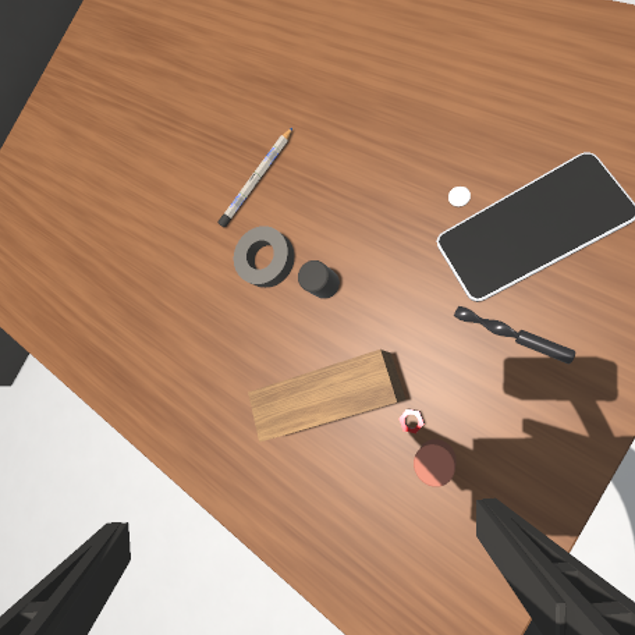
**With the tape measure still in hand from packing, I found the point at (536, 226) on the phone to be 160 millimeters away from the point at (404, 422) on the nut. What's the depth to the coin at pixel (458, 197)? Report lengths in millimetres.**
308 millimeters

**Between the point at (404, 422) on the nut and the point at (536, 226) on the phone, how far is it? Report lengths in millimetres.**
160 millimeters

